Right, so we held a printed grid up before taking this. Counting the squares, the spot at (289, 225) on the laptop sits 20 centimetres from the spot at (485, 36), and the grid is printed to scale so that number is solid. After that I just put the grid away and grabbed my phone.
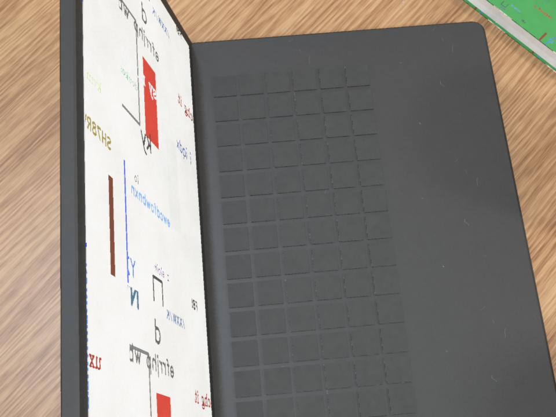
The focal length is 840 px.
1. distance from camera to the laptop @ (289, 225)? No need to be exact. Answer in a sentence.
Seen from the camera, the laptop @ (289, 225) lies at a depth of 55 centimetres.
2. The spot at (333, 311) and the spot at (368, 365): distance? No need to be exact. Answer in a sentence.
The straight-line distance between the spot at (333, 311) and the spot at (368, 365) is 4 centimetres.
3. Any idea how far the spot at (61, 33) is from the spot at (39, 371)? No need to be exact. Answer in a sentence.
Going straight from the spot at (61, 33) to the spot at (39, 371) covers 24 centimetres.
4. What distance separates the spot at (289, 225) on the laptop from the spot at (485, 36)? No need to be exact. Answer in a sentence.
As the crow flies, the spot at (289, 225) on the laptop to the spot at (485, 36) is 20 centimetres.
